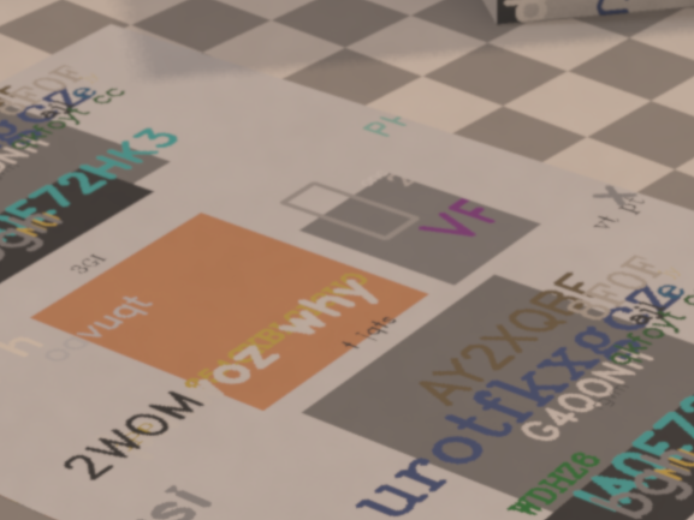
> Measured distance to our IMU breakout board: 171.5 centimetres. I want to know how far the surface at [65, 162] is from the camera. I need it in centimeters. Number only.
80.8
